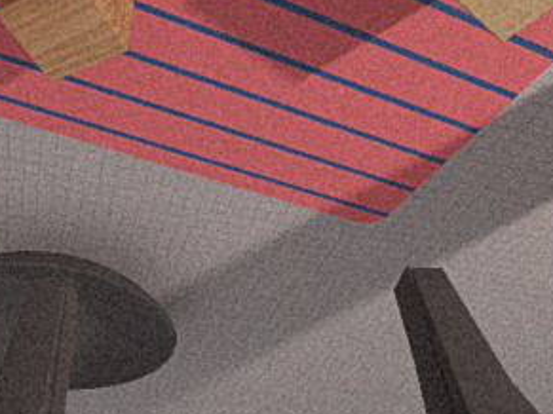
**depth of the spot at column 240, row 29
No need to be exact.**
About 26 cm

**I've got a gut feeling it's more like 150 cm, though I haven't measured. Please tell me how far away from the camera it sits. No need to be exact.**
About 26 cm

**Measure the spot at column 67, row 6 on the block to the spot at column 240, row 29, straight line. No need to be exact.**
About 8 cm

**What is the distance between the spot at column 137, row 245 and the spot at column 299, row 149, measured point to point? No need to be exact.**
About 13 cm

